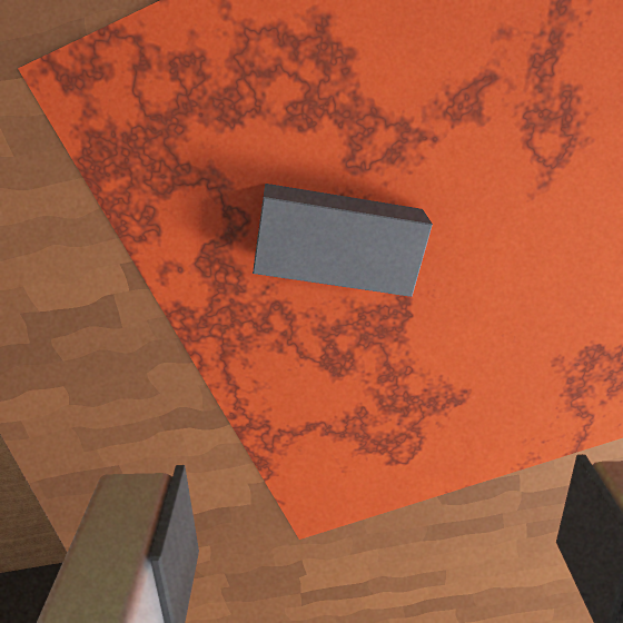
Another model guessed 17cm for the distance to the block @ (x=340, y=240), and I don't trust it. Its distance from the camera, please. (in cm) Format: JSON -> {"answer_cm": 25.8}
